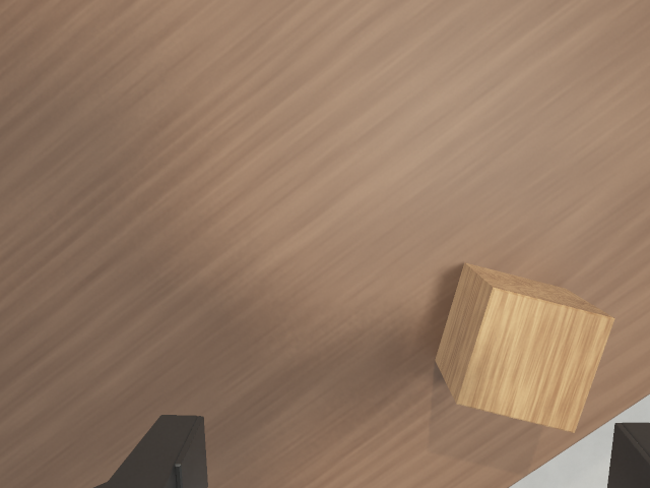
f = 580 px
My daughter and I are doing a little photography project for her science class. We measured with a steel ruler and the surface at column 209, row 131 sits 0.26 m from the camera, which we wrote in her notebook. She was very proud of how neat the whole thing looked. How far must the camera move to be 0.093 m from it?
0.167 m
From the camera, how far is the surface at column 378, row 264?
0.27 m
